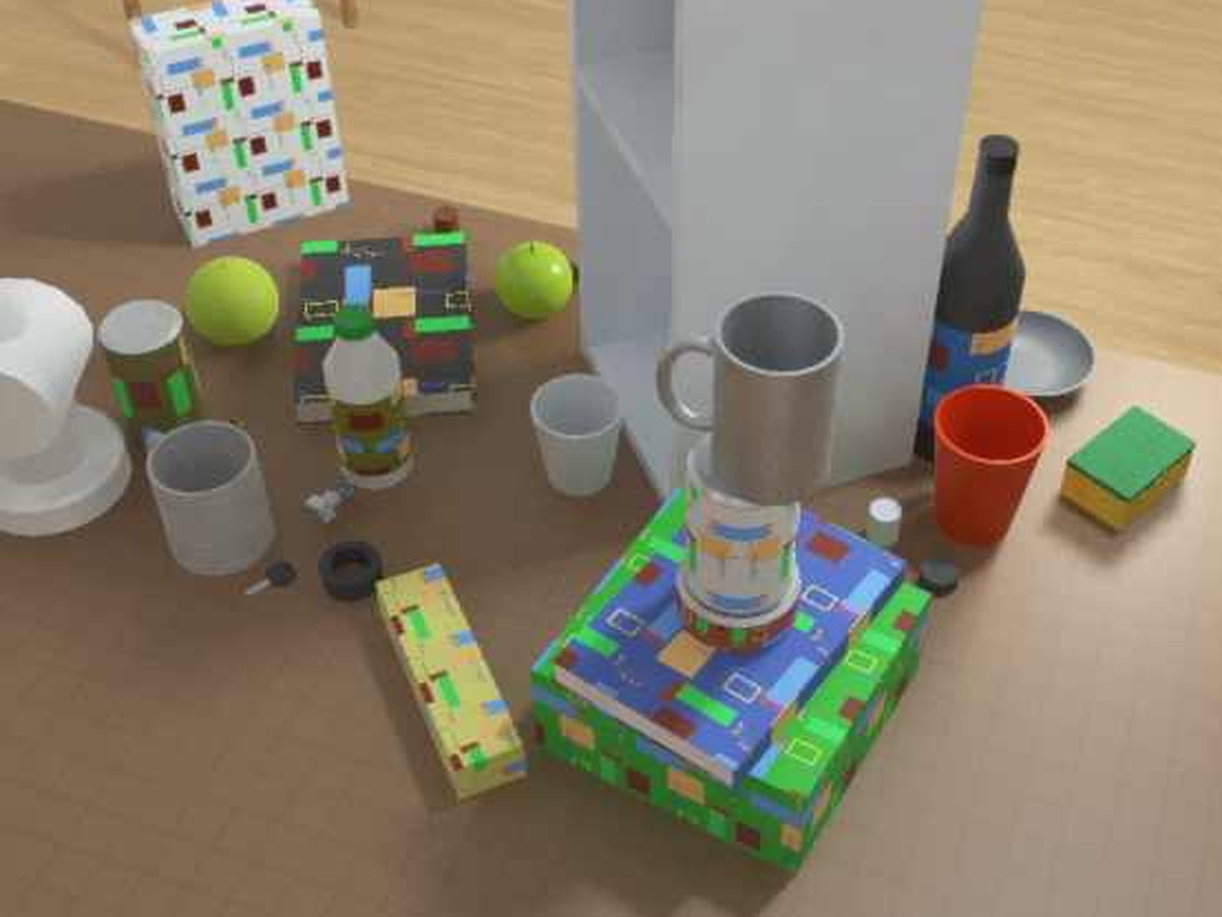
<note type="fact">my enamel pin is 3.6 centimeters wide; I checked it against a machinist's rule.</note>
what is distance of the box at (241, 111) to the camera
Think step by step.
Actual size ≈ 16.2 cm
Edges: (158, 134), (330, 93)
Size in pixels = √((330 − 158)² + (134 − 93)²) = 177 px
Focal length ≈ 1650 px
Distance from the camera = focal length × actual size ÷ size in pixels = 1650 × 16.2 ÷ 177 = 151.0 cm
